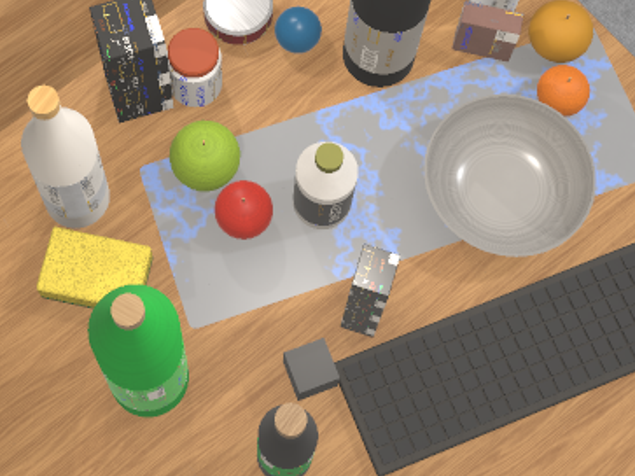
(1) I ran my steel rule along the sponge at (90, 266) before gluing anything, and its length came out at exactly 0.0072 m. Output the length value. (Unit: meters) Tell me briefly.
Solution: It looks closer to 0.12 m, so I'd double-check that 0.0072 m.
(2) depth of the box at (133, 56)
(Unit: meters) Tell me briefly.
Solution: It's 1.5 m away.
